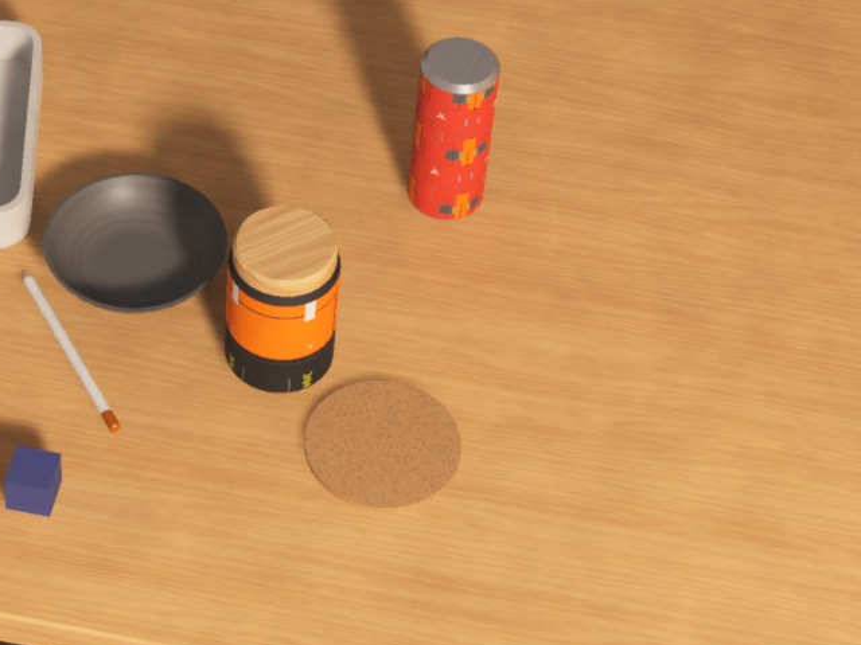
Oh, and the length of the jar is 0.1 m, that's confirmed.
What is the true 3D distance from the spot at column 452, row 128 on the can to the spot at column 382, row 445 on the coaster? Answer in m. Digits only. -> 0.17
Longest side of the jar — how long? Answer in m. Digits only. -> 0.1
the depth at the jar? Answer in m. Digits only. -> 1.29
